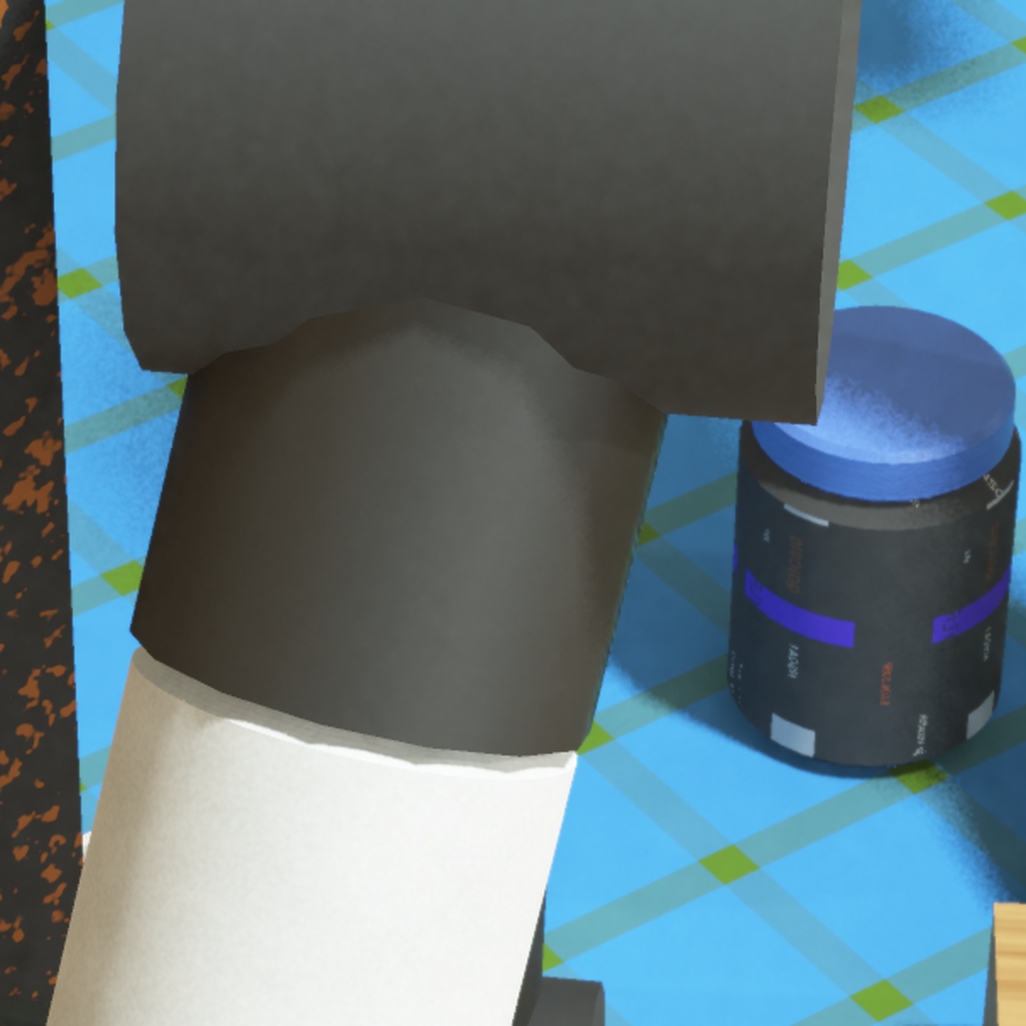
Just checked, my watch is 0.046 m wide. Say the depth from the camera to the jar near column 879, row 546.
1.35 m
